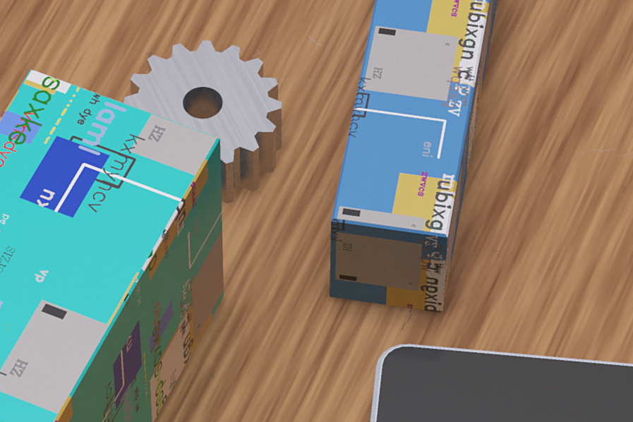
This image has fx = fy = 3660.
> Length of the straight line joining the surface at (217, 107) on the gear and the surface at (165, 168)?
11.4 centimetres
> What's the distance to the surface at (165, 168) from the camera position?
116.9 centimetres
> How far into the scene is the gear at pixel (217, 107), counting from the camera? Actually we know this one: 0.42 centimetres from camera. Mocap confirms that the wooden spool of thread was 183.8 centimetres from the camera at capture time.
That 0.42 centimetres doesn't fit this picture. I'd estimate 128 centimetres.
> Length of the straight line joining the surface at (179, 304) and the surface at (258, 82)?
10.9 centimetres
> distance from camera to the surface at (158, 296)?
117.3 centimetres
